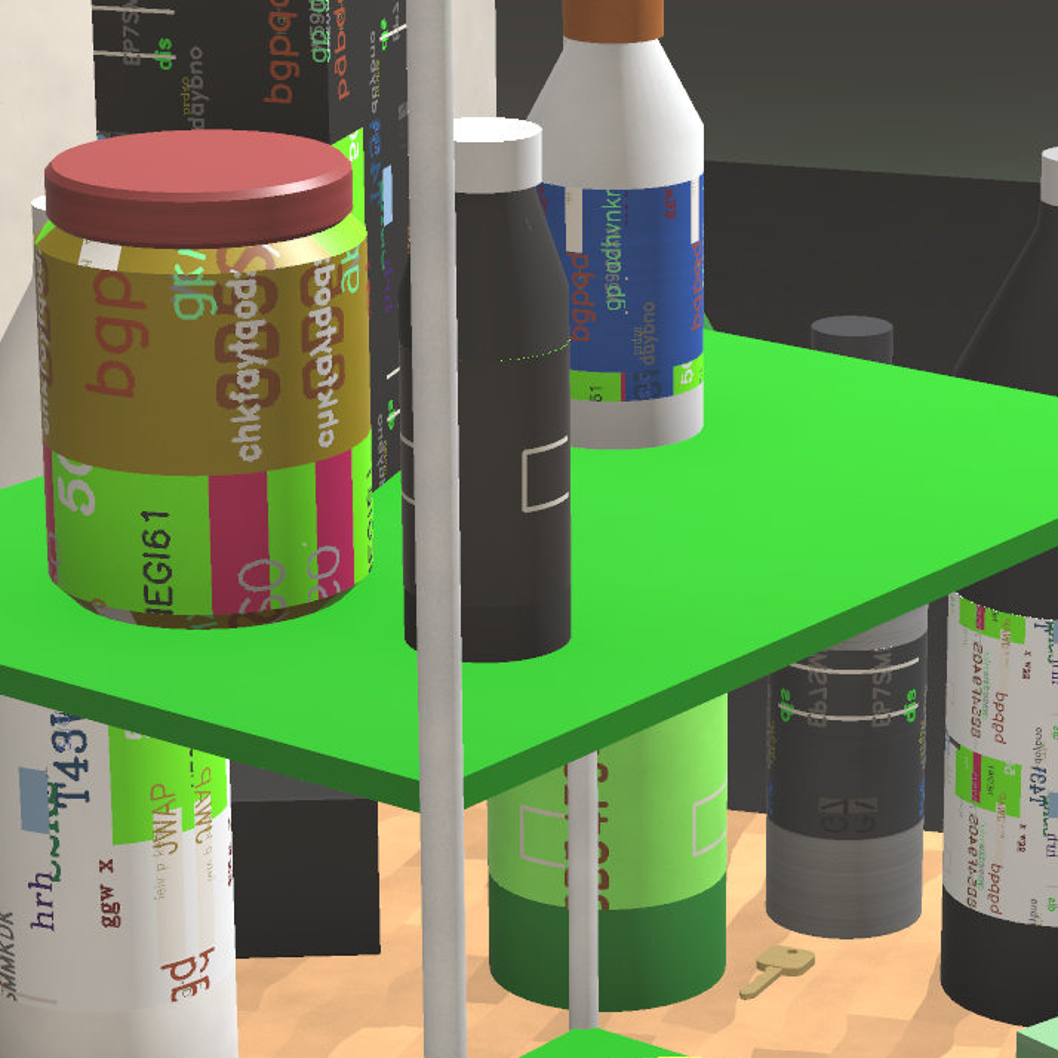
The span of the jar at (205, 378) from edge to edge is 86mm.
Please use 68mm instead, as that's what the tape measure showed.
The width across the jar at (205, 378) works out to 68mm.
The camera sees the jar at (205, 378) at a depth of 892mm.
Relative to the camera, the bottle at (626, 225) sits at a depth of 1025mm.
